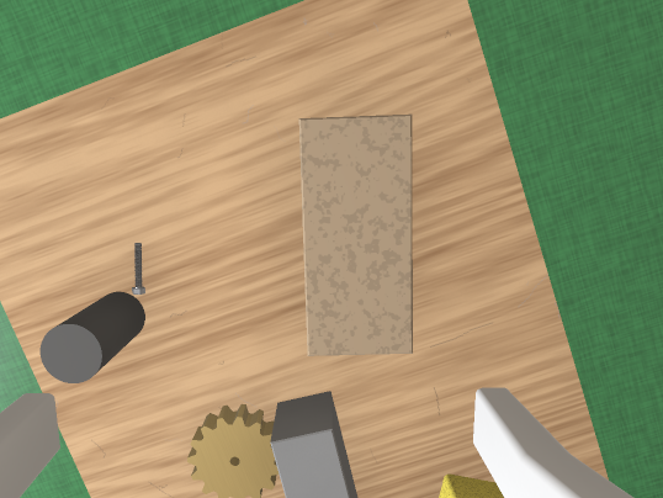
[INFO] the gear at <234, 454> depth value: 292mm
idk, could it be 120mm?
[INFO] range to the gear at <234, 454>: 292mm
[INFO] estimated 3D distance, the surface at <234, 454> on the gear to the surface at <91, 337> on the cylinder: 107mm
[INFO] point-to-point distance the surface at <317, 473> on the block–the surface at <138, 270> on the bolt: 140mm
